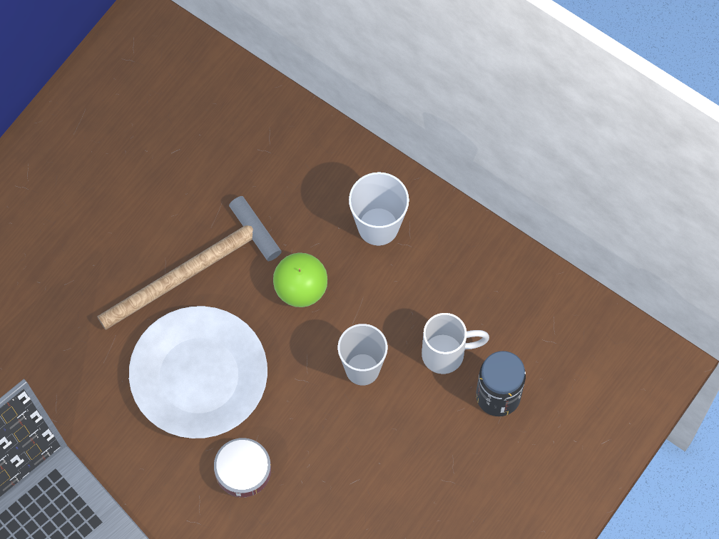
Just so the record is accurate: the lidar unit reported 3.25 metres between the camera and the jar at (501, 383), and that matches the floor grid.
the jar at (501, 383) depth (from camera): 3.25 metres
